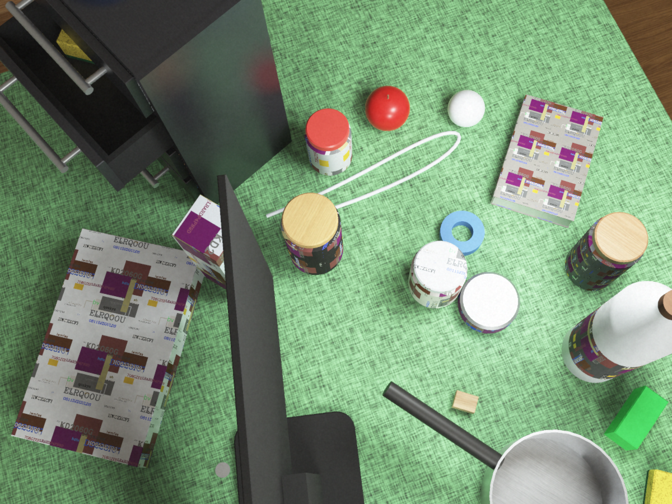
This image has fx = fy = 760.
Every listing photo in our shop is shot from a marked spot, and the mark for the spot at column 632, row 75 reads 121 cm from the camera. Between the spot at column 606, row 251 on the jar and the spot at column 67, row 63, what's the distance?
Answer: 69.4 cm
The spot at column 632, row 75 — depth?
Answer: 121 cm
